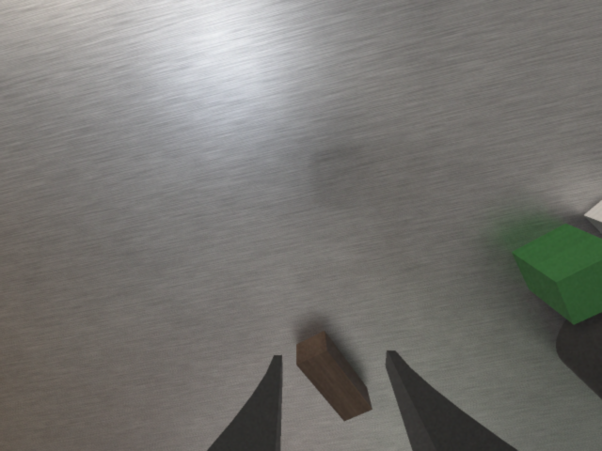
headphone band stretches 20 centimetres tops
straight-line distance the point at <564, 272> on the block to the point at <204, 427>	29 centimetres.
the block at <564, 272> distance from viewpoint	16 centimetres.
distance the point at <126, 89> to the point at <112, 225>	8 centimetres.
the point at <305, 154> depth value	17 centimetres.
